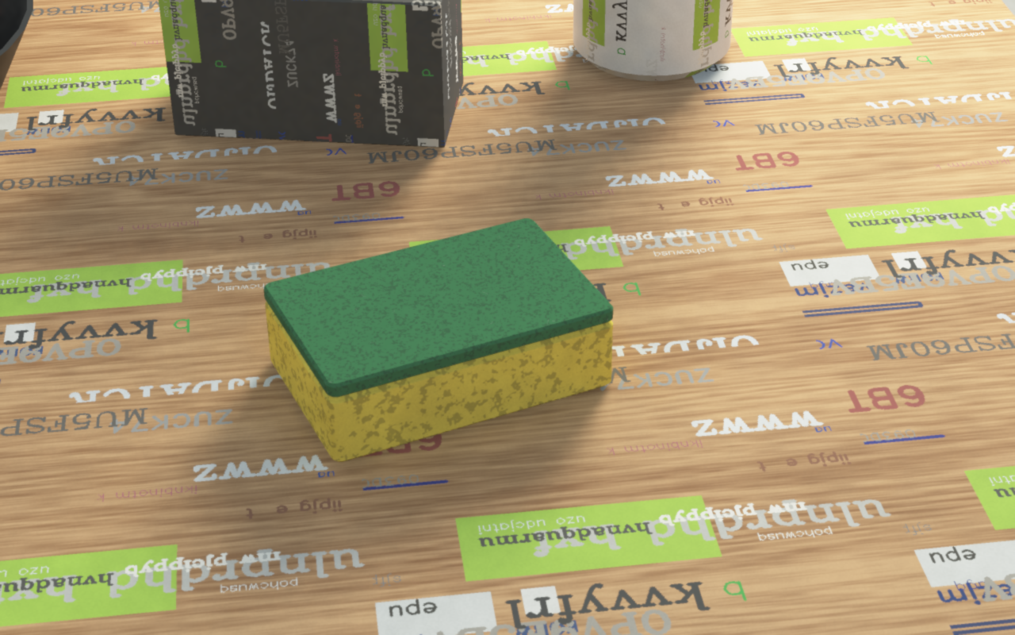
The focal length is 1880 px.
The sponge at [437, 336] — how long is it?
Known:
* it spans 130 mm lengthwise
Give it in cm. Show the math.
Actual size = 13.0 cm, as given
There's nothing to calculate: the length is 13.0 cm.
